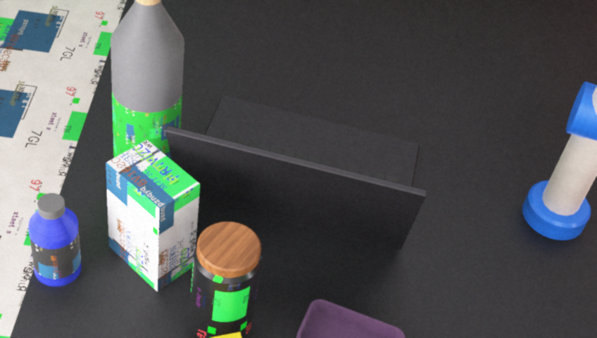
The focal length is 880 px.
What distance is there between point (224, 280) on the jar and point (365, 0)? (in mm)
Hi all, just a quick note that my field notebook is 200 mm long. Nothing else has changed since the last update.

Around 794 mm.

